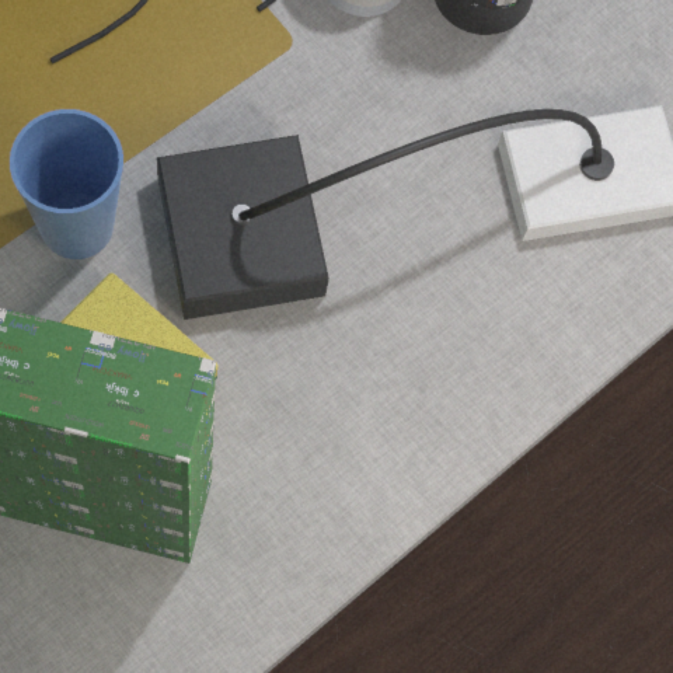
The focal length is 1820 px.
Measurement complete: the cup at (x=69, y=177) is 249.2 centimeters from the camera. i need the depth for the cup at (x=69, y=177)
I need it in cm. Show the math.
Depth ≈ 249.2 cm (as stated)
No estimate is needed, so the answer is 249.2 cm.
